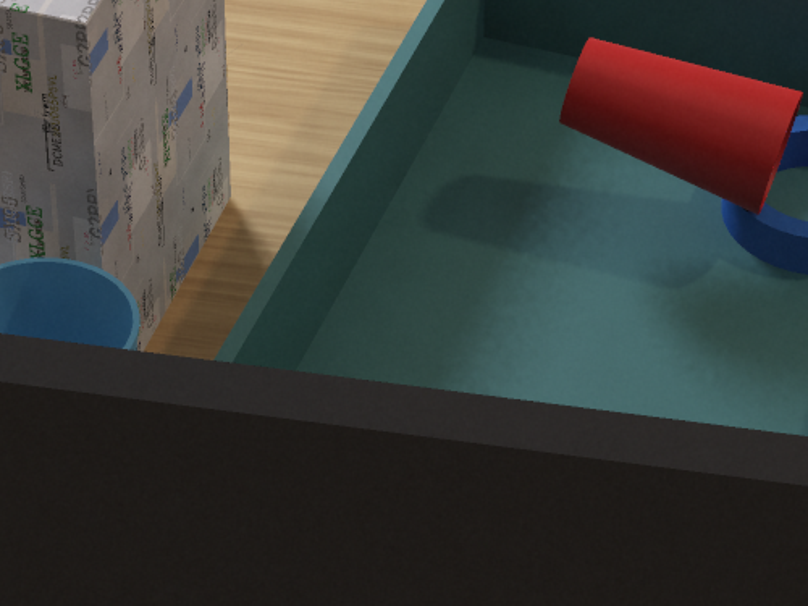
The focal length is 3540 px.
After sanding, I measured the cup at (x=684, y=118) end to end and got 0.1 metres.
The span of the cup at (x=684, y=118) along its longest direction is 0.1 metres.
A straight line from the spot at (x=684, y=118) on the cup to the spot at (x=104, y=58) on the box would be 0.28 metres long.
